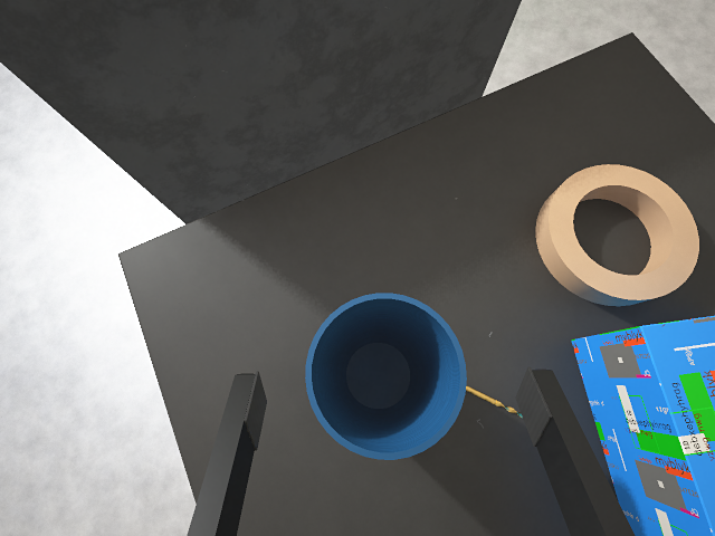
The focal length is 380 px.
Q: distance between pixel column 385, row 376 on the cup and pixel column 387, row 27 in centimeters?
That's roughly 39.9 cm.
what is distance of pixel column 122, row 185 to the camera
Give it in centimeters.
103.1 cm, roughly.
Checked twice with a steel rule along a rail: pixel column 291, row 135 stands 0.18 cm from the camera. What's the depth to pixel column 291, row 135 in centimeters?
It looks closer to 54.1 cm, so I'd double-check that 0.18 cm.
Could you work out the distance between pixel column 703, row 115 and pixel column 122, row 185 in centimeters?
approx 117.8 cm
